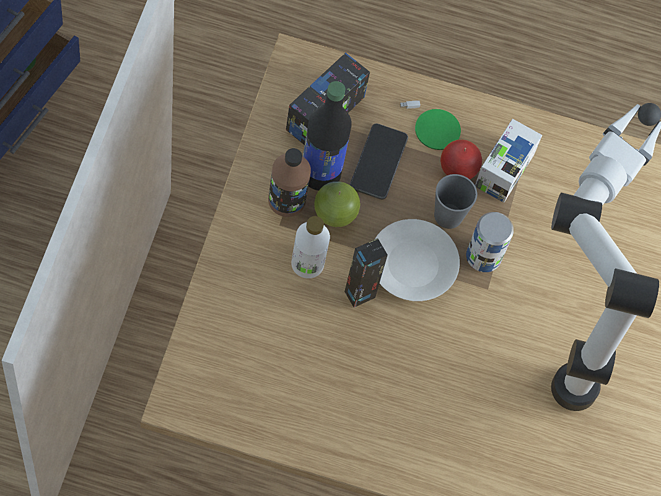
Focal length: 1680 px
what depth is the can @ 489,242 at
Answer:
The depth is 2.96 metres.
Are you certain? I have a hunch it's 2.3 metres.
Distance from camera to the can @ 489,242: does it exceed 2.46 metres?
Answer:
Yep
